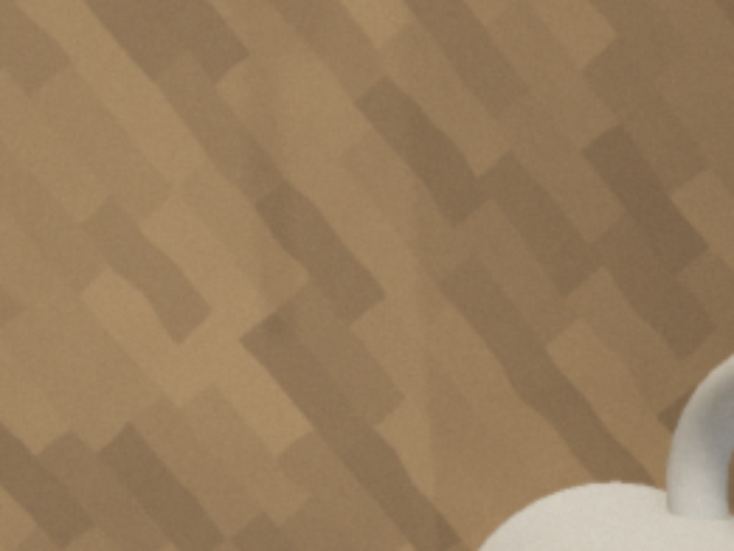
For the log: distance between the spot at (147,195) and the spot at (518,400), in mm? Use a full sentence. The Euclidean distance from the spot at (147,195) to the spot at (518,400) measures 92 mm.
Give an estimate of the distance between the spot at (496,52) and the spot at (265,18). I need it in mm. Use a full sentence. Measured in 3D, the distance from the spot at (496,52) to the spot at (265,18) is 48 mm.
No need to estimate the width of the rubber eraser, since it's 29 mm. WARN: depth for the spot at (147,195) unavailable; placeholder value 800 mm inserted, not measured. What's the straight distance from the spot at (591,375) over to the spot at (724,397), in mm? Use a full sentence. A string stretched from the spot at (591,375) to the spot at (724,397) would measure 38 mm.
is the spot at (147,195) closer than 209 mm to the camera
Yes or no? yes
